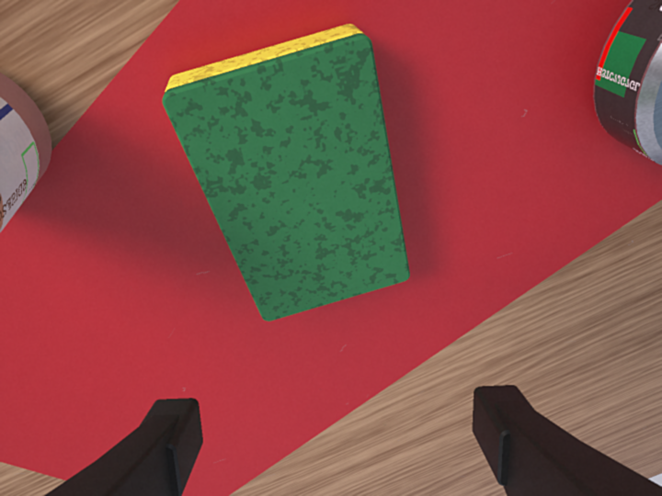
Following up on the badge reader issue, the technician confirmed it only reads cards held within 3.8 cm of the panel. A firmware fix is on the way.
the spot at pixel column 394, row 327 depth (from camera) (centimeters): 27.5
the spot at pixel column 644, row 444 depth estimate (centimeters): 43
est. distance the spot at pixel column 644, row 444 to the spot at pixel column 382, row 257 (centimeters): 39.2
